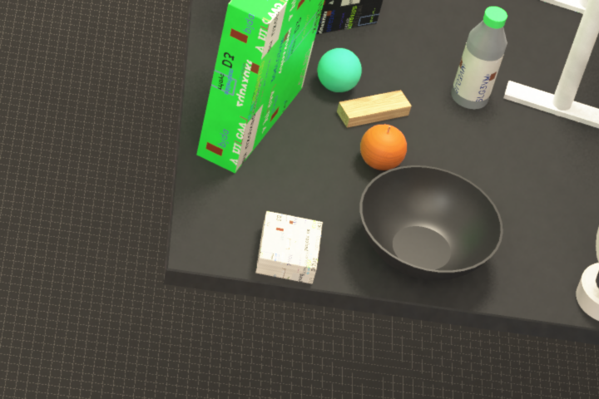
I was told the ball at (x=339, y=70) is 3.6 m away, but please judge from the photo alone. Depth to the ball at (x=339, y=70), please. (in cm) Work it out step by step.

Physical size ~ 5.9 cm
Endpoints: (324, 85), (355, 55)
Size in pixels = sqrt((355 - 324)**2 + (85 - 55)**2) = 43 px
Focal length ~ 2220 px
Depth = focal length * physical size / size in pixels = 2220 * 5.9 / 43 = 304.6 cm
